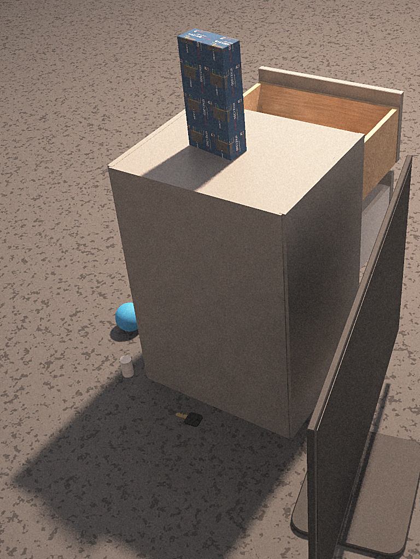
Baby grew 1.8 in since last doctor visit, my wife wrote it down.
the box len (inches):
7
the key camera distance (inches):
54.3
